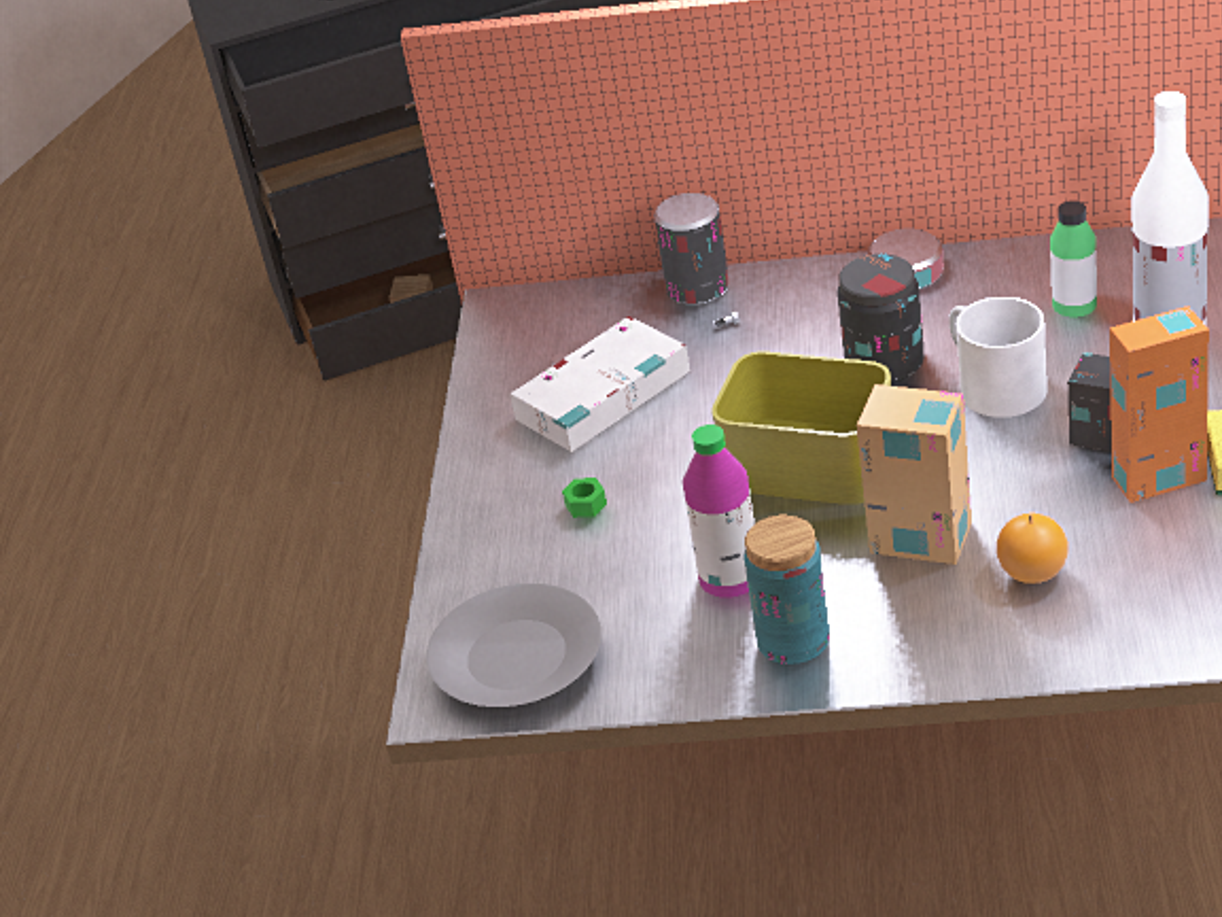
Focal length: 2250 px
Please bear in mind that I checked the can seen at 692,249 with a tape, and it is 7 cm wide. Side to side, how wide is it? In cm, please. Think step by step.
True size = 7.0 cm, as given
There's nothing to calculate: the width is 7.0 cm.
